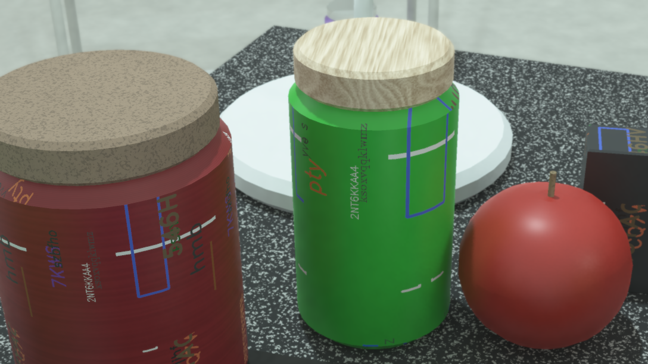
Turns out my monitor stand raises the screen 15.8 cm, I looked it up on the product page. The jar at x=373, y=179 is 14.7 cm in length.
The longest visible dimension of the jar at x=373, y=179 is 14.7 cm.
